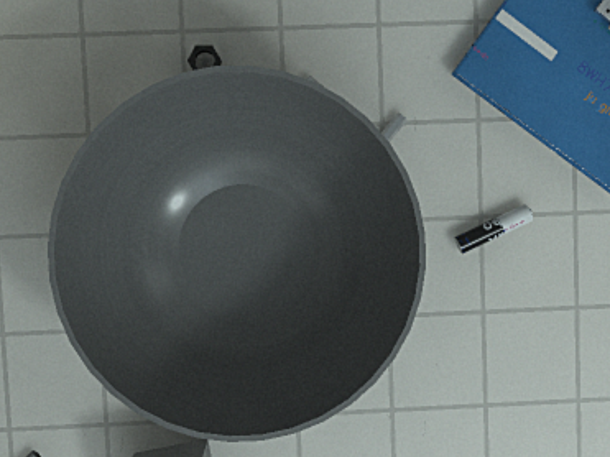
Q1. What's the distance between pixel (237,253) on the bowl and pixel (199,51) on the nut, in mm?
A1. Measured in 3D, the distance from pixel (237,253) on the bowl to pixel (199,51) on the nut is 112 mm.

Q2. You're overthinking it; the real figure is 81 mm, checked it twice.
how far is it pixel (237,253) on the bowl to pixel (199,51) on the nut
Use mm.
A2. As the crow flies, pixel (237,253) on the bowl to pixel (199,51) on the nut is 81 mm.

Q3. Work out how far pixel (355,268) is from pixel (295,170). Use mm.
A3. From pixel (355,268) to pixel (295,170) it is 46 mm.

